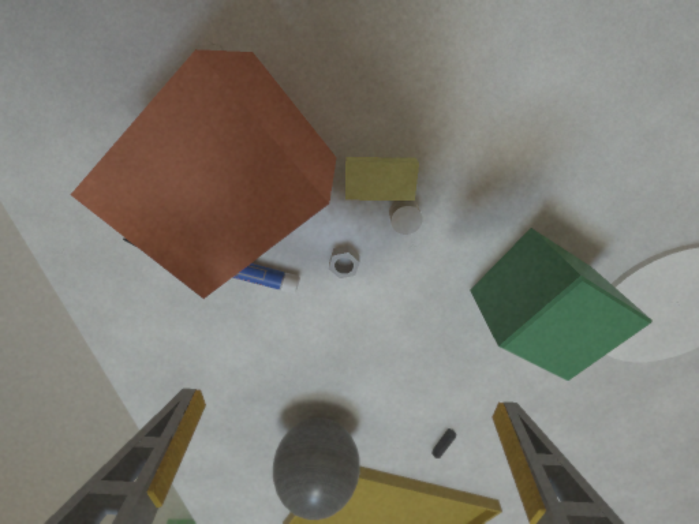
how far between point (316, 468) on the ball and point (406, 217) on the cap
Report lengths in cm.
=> About 18.1 centimetres.
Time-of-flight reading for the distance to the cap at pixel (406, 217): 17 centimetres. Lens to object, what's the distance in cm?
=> 17 centimetres from the camera.
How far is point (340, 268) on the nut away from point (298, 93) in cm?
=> 9.4 centimetres
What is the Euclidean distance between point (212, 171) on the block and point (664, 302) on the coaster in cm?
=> 26.6 centimetres
